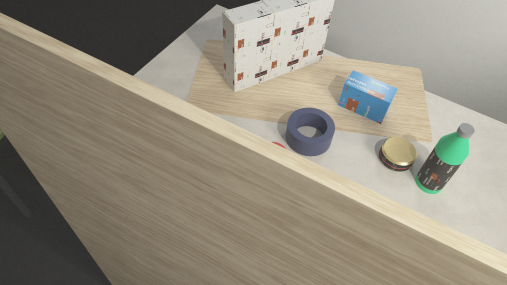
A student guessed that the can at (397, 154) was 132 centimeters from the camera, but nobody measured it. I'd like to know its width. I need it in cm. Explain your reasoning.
Depth ≈ 95.2 cm
Endpoints: (381, 146), (414, 162)
Apparent span = √((414 - 381)² + (162 - 146)²) = 37 px
Focal length ≈ 410 px
Real span = depth · apparent span / focal length = 95.2 · 37 / 410 = 8.6 cm
